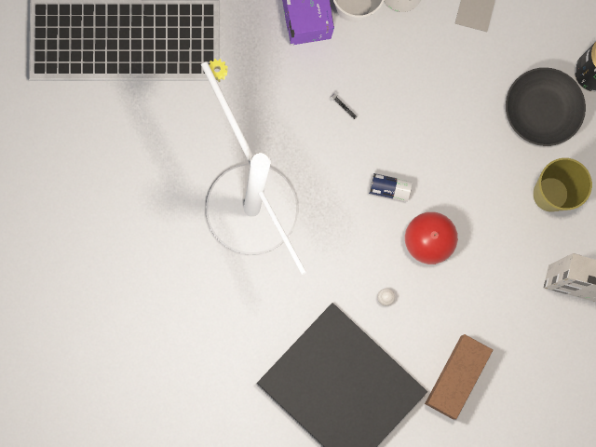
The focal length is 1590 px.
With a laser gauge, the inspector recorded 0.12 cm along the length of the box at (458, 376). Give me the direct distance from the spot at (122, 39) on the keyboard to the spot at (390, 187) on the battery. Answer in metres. 0.48m
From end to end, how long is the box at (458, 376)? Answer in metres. That 0.12 cm doesn't fit this picture. I'd estimate 0.12m.
